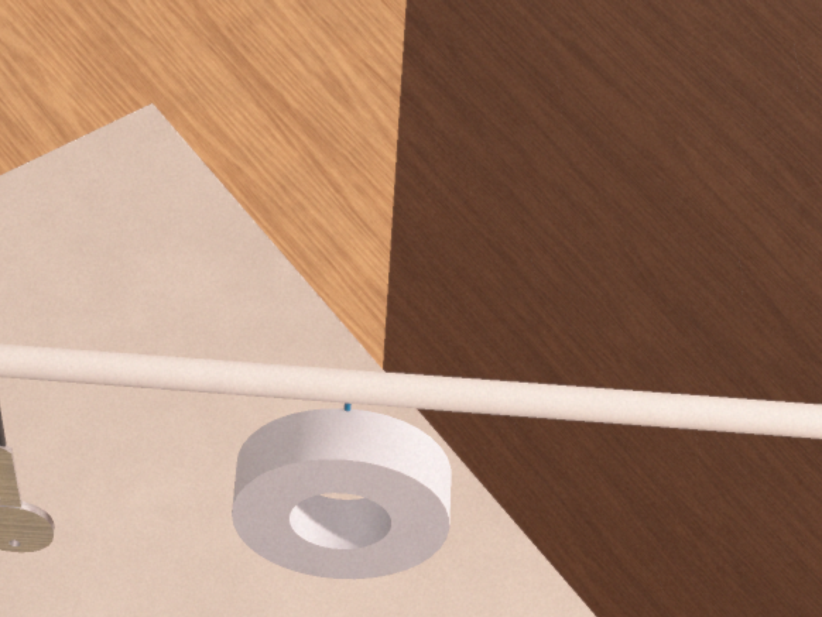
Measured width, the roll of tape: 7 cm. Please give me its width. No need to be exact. 7 cm
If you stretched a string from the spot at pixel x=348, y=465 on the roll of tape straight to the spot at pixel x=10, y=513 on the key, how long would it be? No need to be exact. 14 cm
